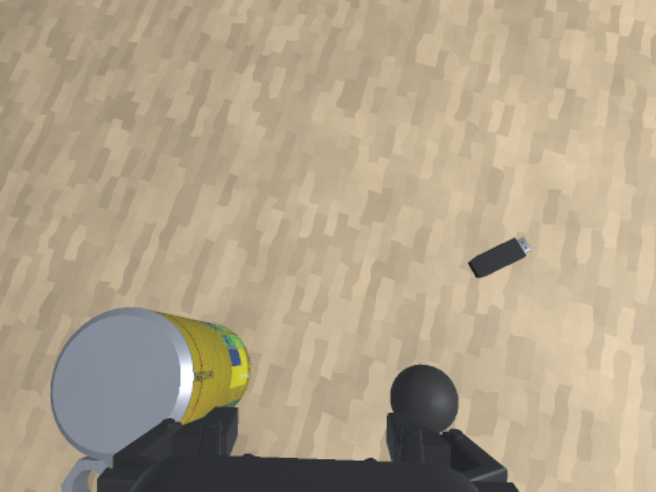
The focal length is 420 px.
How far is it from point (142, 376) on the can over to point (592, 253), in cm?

30.7

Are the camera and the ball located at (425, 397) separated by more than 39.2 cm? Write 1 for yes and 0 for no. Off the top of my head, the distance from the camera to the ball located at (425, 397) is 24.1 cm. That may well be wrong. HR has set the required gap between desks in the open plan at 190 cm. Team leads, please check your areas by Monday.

0.

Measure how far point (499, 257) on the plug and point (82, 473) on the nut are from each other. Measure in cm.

32.3

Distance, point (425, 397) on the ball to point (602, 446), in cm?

13.1

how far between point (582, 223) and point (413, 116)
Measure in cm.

15.2

